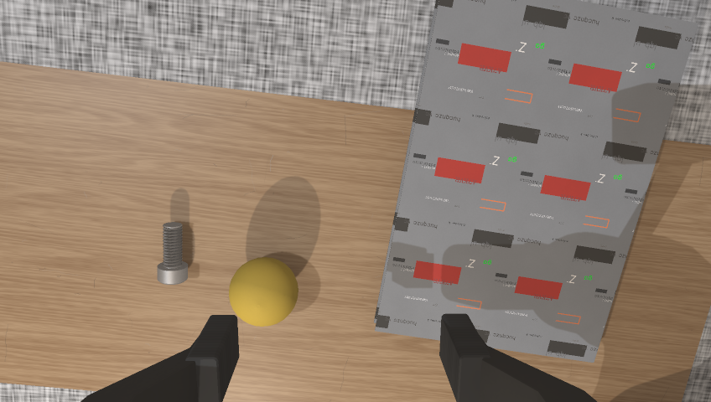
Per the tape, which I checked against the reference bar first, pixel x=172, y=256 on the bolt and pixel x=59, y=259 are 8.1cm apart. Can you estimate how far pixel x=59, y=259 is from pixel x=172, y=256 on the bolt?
8.1cm
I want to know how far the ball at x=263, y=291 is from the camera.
29cm
